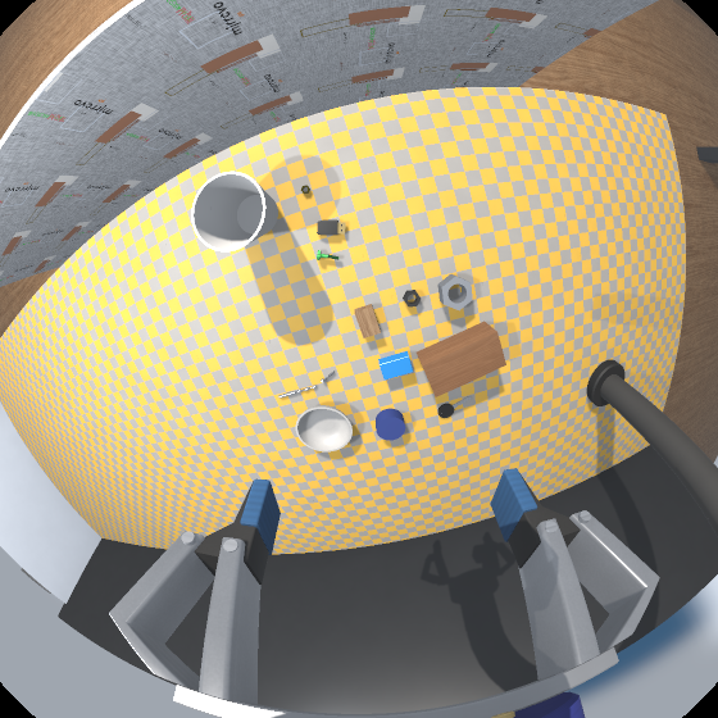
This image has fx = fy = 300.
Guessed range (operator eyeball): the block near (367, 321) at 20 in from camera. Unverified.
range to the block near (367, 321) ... 14.5 in
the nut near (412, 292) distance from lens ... 14.2 in
